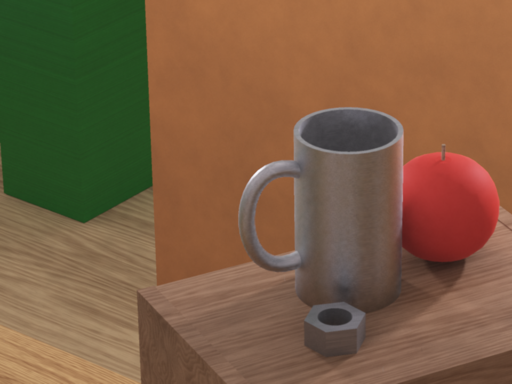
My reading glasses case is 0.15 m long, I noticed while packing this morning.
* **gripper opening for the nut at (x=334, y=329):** 0.04 m
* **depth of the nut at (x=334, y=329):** 1.3 m
